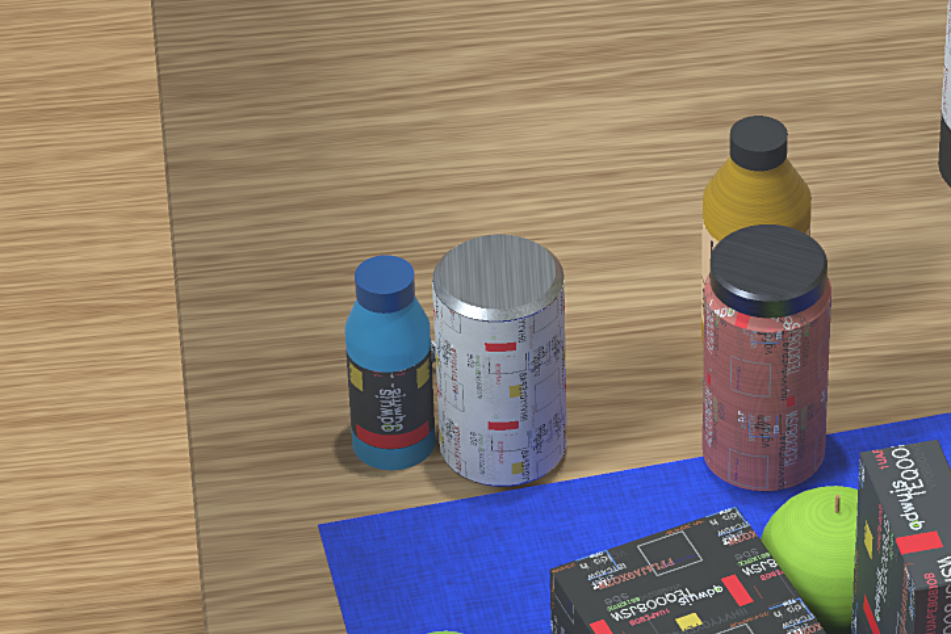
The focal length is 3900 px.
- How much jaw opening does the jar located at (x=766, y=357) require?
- about 0.06 metres
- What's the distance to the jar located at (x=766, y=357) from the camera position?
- about 1.95 metres
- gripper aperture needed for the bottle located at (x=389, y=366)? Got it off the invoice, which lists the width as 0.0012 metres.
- Roughly 0.04 metres. The 0.0012 metres figure must have the wrong number or unit.
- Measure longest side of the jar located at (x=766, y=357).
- about 0.14 metres
